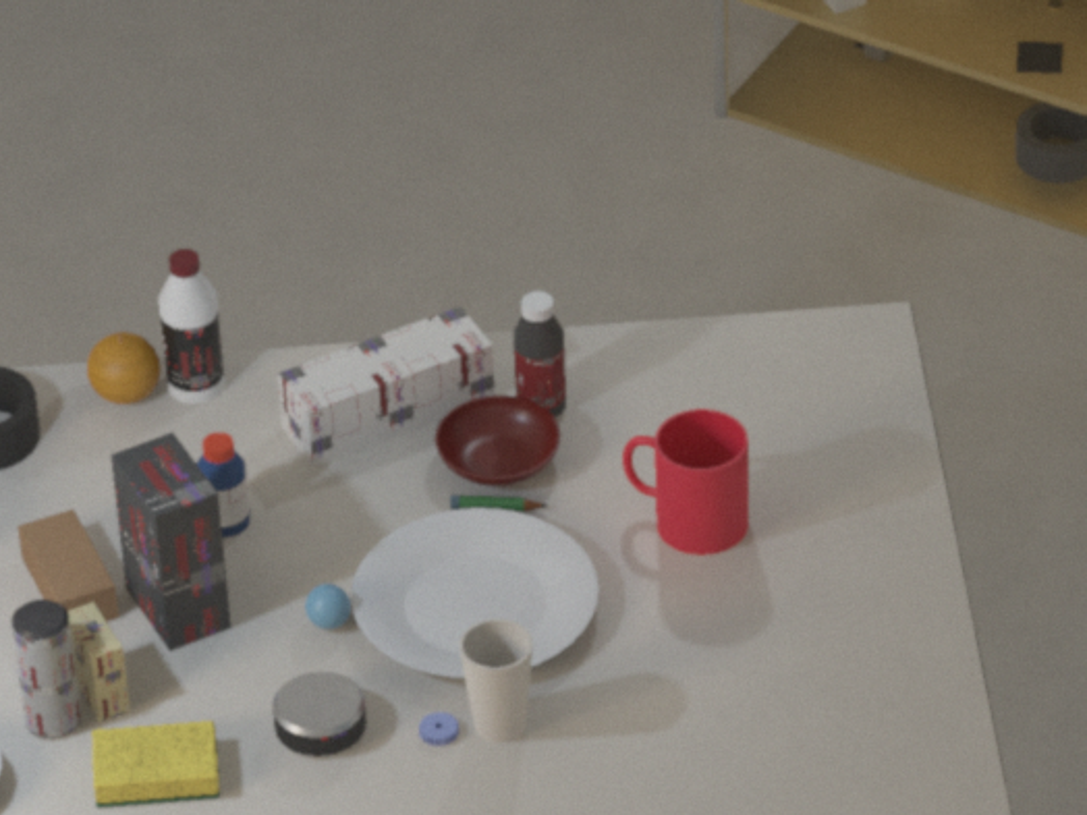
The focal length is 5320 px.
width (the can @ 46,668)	5 cm
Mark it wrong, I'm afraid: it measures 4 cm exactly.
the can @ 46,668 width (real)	4 cm
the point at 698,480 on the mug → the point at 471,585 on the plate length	19 cm
